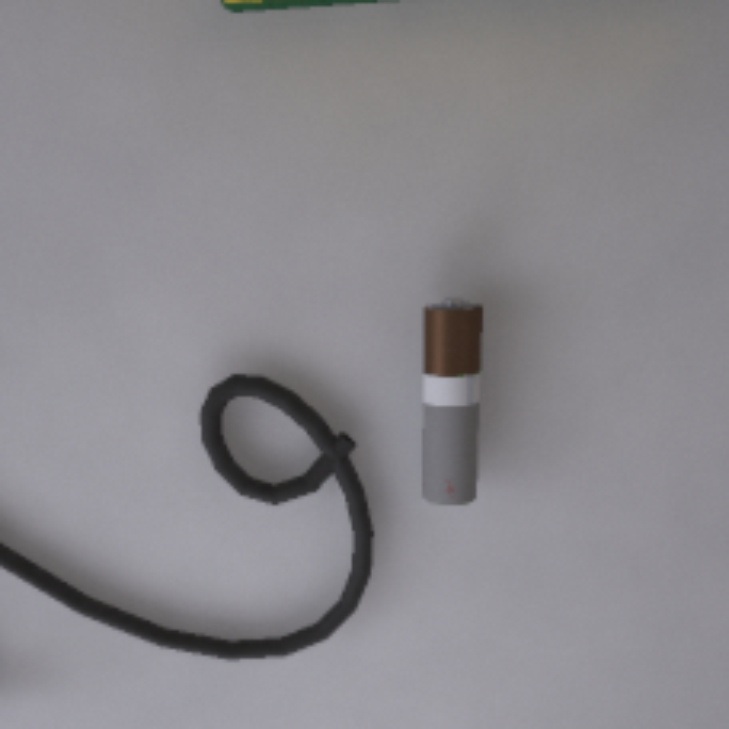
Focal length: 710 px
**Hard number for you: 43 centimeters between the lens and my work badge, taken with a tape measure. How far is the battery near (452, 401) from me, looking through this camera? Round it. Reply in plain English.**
The z-distance from the camera to the battery near (452, 401) is 18 centimeters.

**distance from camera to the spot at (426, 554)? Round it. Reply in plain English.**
Seen from the camera, the spot at (426, 554) lies at a depth of 20 centimeters.

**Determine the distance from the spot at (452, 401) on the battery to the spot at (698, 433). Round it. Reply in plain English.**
The distance from the spot at (452, 401) on the battery to the spot at (698, 433) is 7 centimeters.

